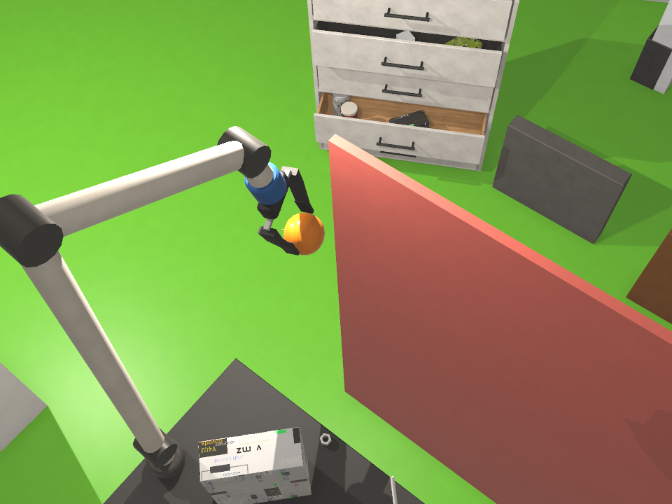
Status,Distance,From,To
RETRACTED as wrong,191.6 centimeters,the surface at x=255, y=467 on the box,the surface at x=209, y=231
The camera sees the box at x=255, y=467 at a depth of 114.6 centimeters.
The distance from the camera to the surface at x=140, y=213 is 280.7 centimeters.
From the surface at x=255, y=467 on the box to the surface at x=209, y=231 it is 169.8 centimeters.
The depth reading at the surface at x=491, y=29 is 224.2 centimeters.
